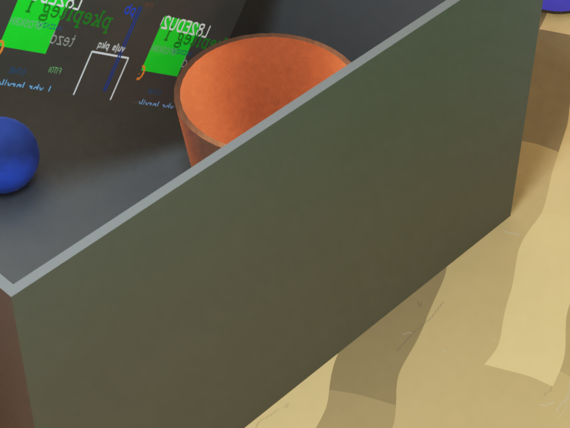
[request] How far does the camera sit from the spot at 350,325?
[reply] 710 mm
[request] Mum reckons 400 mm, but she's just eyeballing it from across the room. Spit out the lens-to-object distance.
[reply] 710 mm
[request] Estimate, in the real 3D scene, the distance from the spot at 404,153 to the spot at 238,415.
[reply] 138 mm
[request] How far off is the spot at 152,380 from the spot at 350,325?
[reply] 136 mm
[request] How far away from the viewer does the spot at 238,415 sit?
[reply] 674 mm
